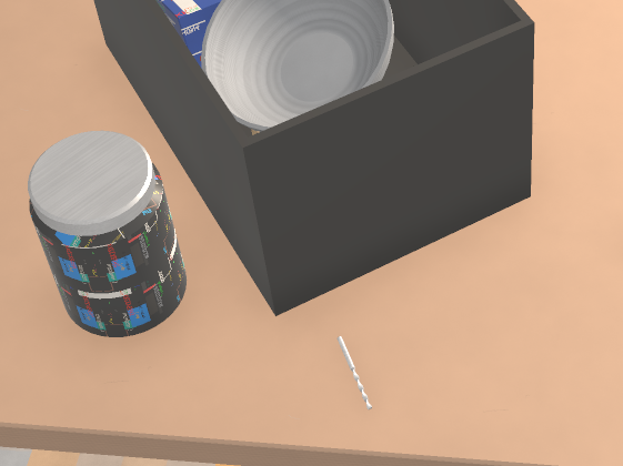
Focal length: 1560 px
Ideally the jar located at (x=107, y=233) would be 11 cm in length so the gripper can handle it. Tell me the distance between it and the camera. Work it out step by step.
Actual span ≈ 13.8 cm
Endpoints: (75, 134), (141, 332)
Apparent span = √((141 - 75)² + (332 - 134)²) = 209 px
Depth = focal length × actual span / apparent span = 1560 × 13.8 / 209 = 103.0 cm
